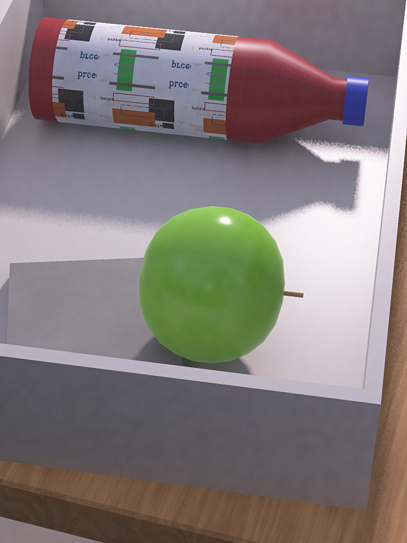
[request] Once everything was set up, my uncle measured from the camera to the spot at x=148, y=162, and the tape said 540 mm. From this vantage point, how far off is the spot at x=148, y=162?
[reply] 540 mm
